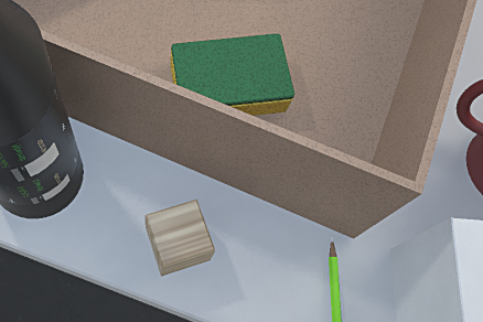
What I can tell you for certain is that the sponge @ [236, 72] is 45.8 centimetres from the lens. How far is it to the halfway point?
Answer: 22.9 centimetres
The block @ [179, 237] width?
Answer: ~4.2 centimetres
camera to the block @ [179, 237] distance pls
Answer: ~40 centimetres
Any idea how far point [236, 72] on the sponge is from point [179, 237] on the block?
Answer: ~14.8 centimetres
